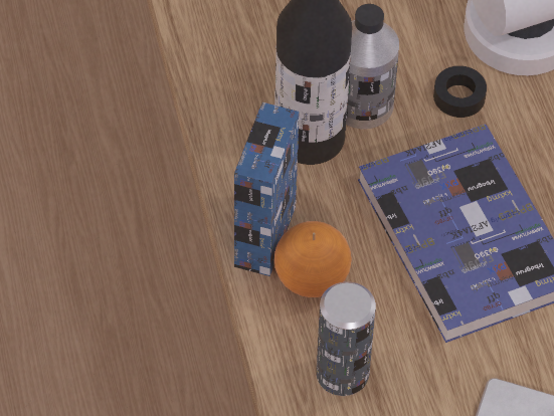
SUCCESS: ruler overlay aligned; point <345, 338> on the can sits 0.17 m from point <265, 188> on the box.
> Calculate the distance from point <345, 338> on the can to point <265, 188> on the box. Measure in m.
It's 0.17 m, as stated.
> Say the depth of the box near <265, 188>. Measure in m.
Depth: 2.21 m.
